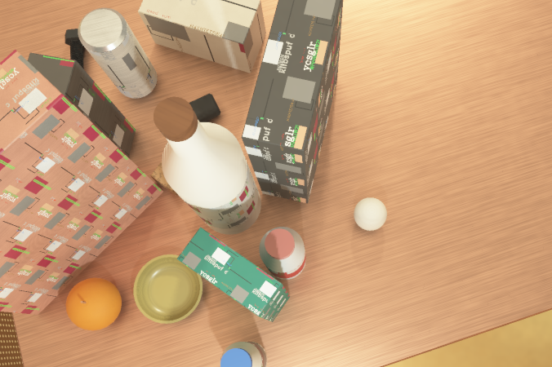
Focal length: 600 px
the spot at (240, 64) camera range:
77.7 centimetres.
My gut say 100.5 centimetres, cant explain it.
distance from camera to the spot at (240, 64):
77.7 centimetres.
